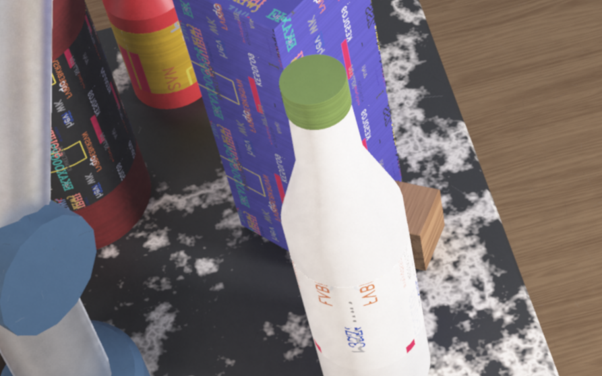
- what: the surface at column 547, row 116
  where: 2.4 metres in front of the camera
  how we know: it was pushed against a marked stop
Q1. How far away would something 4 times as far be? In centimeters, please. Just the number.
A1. 960

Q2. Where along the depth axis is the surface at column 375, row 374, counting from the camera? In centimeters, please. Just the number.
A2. 107.7

